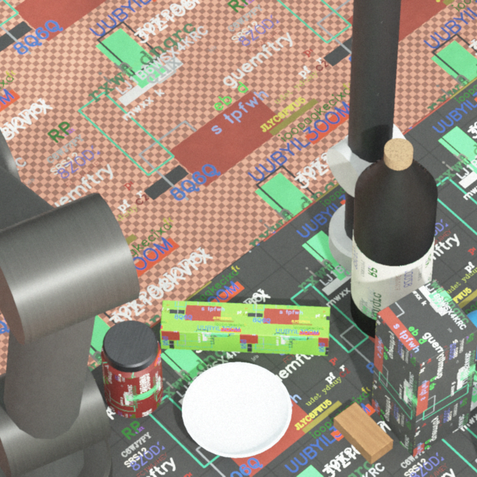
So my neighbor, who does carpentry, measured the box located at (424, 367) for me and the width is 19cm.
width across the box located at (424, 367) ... 19cm
